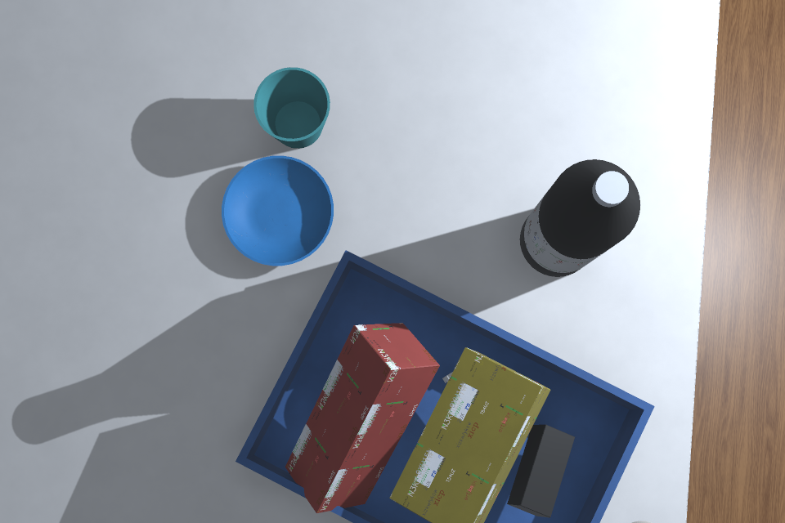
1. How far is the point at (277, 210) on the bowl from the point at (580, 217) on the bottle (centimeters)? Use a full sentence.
The Euclidean distance from the point at (277, 210) on the bowl to the point at (580, 217) on the bottle measures 40.7 centimeters.
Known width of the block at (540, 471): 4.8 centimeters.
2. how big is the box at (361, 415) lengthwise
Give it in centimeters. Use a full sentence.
The span of the box at (361, 415) along its longest direction is 22.7 centimeters.
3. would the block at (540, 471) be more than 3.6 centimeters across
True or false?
true
